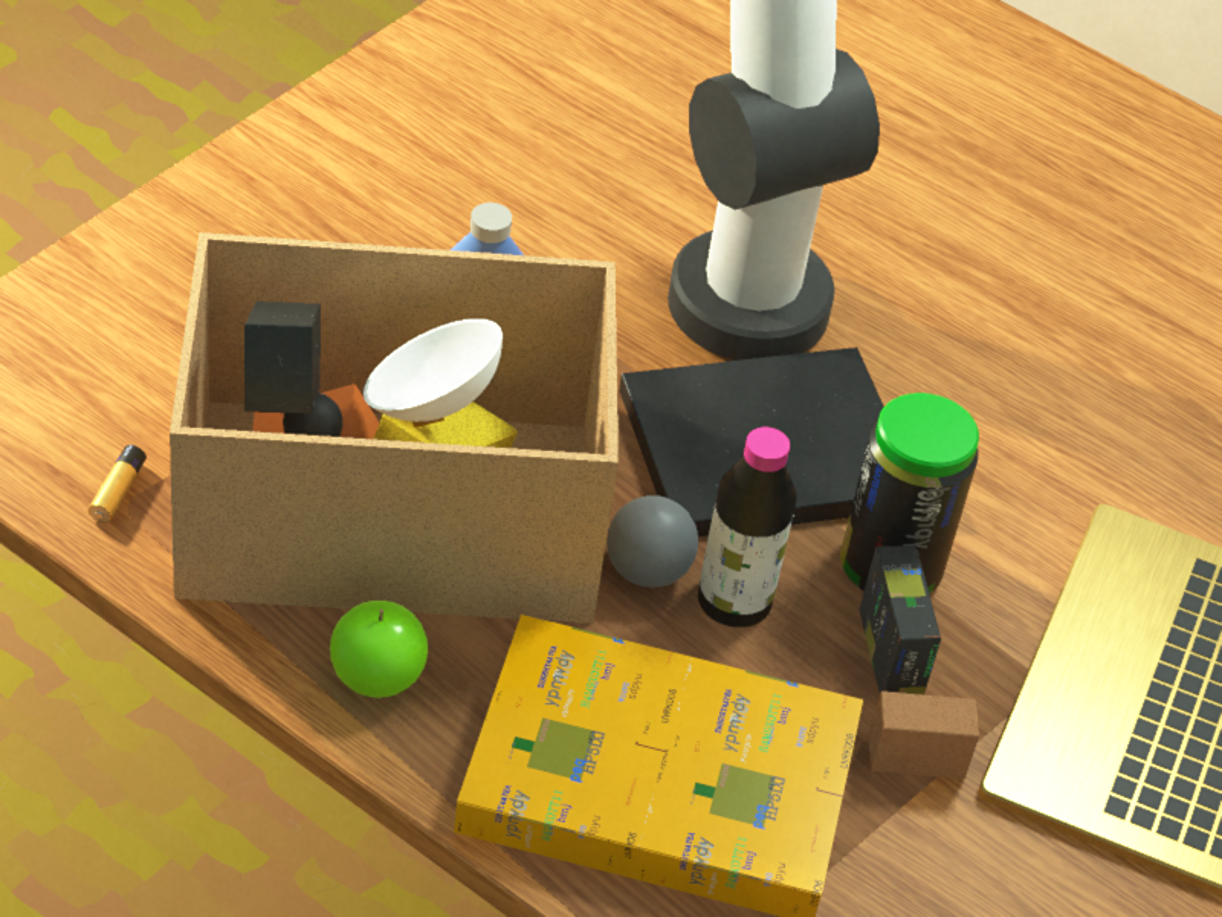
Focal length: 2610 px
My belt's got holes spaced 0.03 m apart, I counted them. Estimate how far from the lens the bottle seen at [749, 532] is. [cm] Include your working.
Actual size ≈ 5.4 cm
Edge pixels: (712, 519), (787, 534)
Size in pixels = √((787 - 712)² + (534 - 519)²) = 76 px
Depth = focal length · actual size / size in pixels = 2610 · 5.4 / 76 = 185.4 cm
